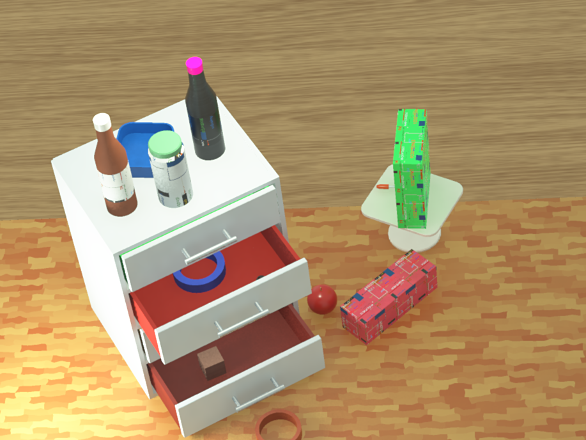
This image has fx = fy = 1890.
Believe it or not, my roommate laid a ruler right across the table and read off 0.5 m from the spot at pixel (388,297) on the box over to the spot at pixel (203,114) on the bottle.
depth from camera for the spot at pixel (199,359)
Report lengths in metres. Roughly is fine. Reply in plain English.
The depth is 3.2 m.

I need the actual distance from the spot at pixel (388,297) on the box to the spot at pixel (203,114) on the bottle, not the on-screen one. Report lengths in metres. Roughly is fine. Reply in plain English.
It comes to 0.5 m.

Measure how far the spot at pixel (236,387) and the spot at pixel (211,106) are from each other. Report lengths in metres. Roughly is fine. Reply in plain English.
Straight line: 0.5 m.

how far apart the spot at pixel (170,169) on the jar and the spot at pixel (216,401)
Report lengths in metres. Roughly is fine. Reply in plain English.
Straight line: 0.4 m.

